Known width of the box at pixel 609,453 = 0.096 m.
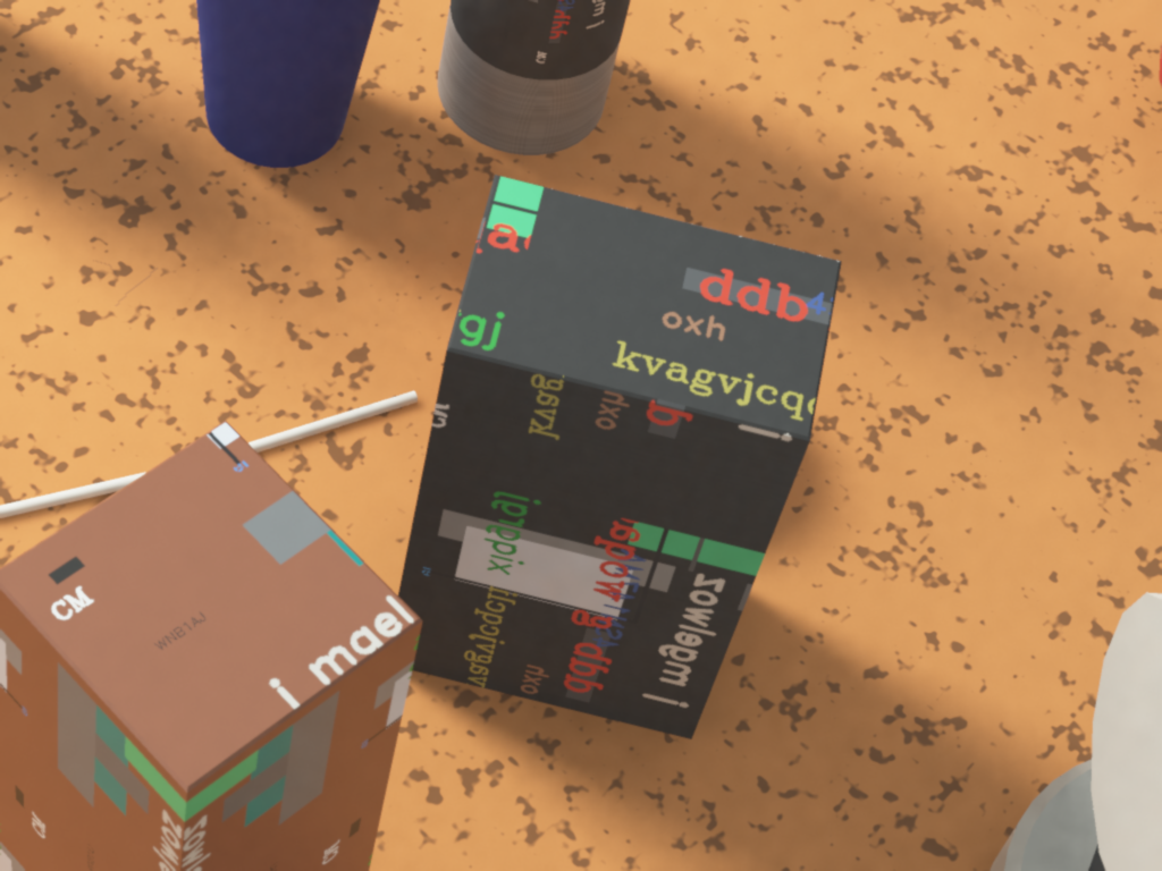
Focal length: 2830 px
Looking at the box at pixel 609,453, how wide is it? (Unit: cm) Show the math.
Physical size = 9.6 cm (as stated)
No estimate is needed, so the answer is 9.6 cm.
